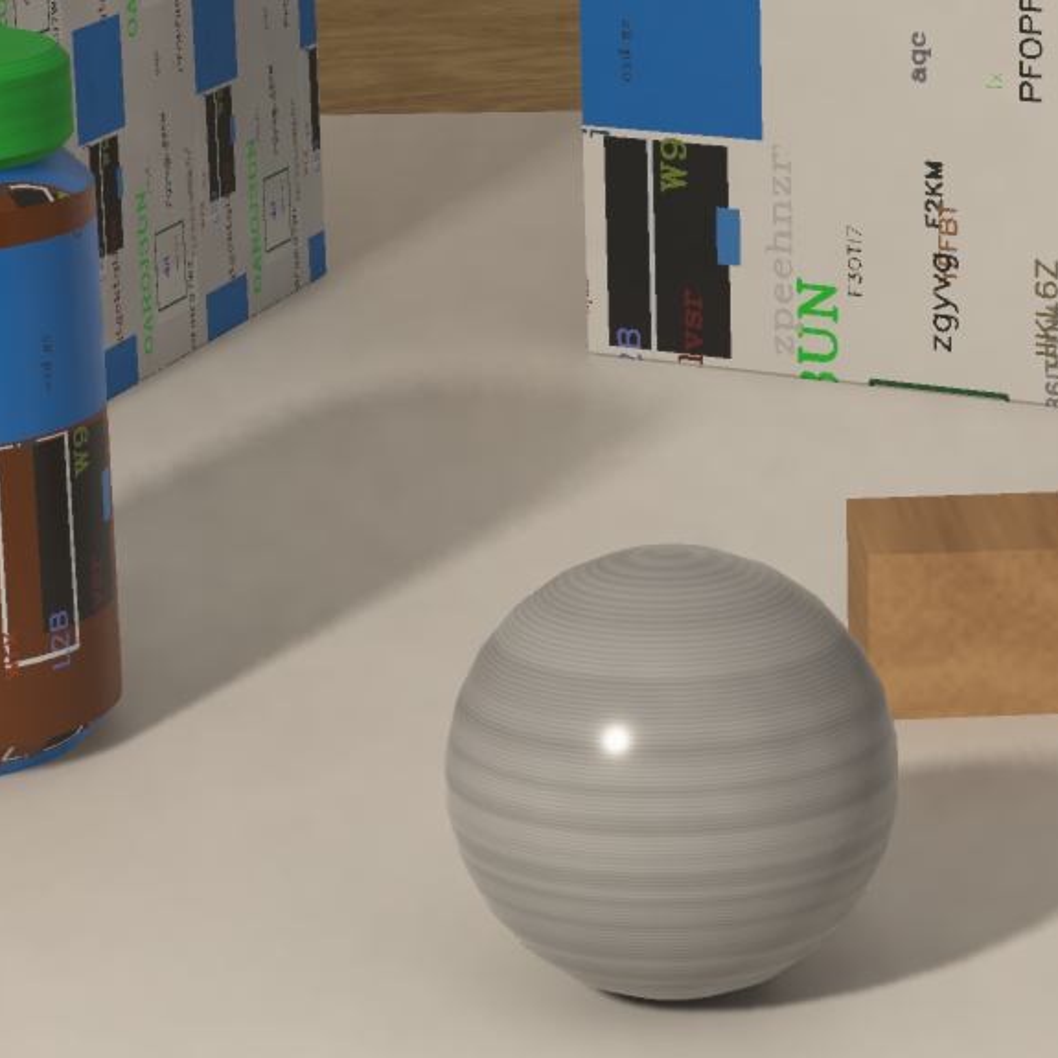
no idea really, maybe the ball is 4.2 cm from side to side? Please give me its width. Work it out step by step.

Distance ≈ 59.5 cm
Opposite edges: (446, 772), (897, 772)
Apparent span = 897 - 446 = 451 px
Focal length ≈ 4790 px
Physical span = distance · apparent span / focal length = 59.5 · 451 / 4790 = 5.6 cm
